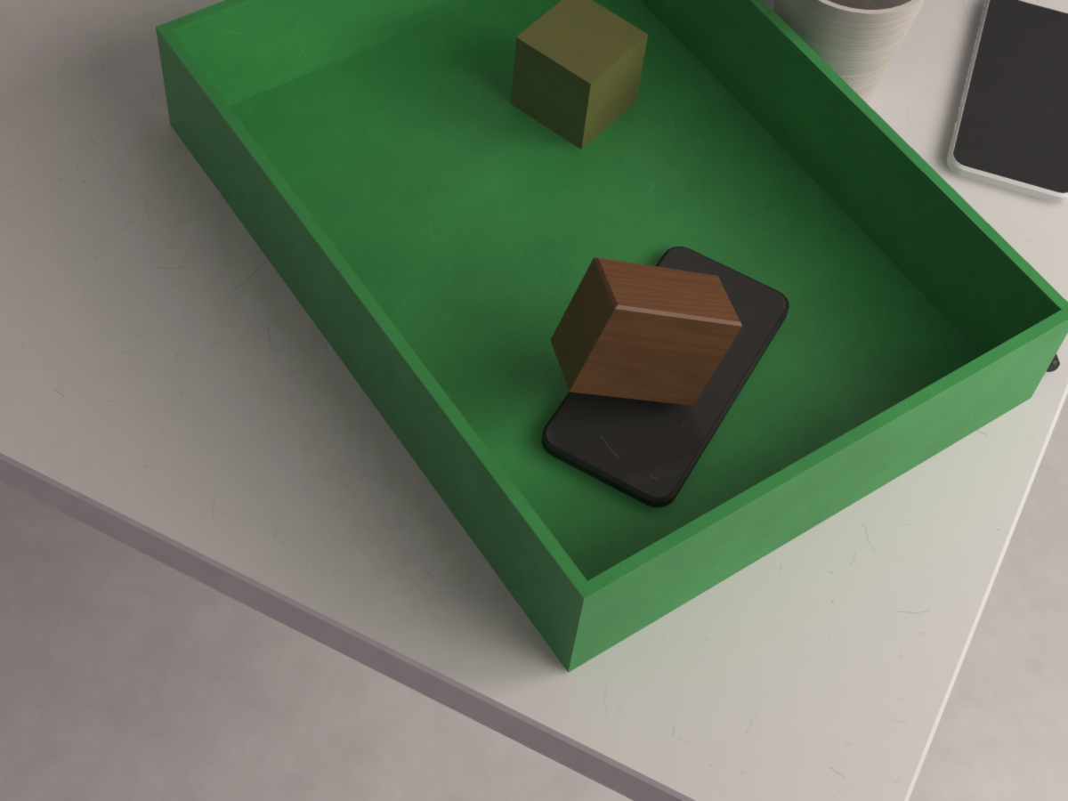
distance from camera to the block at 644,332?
approx. 31.9 inches
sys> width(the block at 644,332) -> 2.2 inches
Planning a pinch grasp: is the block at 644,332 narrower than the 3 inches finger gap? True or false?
true
